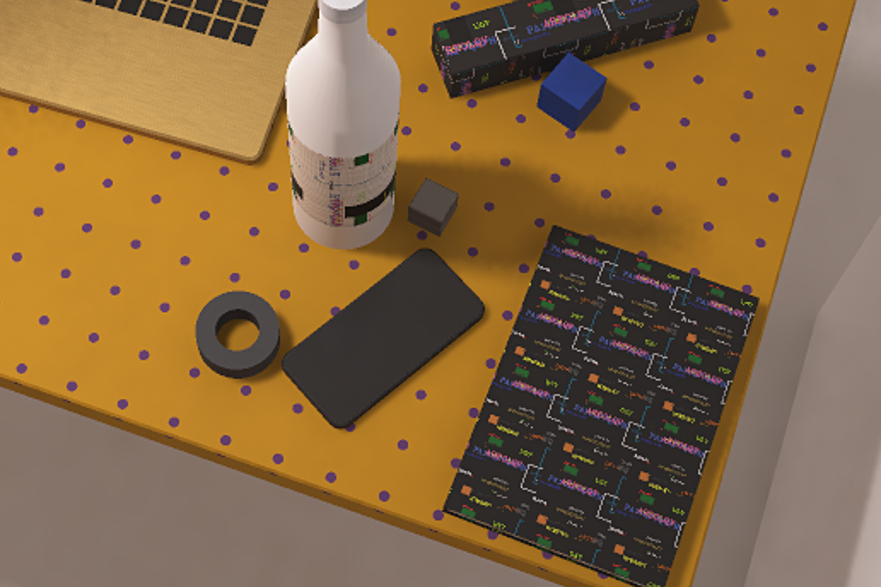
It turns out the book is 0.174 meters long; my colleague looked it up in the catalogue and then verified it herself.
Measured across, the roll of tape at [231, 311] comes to 0.044 meters.
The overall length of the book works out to 0.174 meters.
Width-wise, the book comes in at 0.117 meters.
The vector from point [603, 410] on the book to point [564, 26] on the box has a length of 0.225 meters.
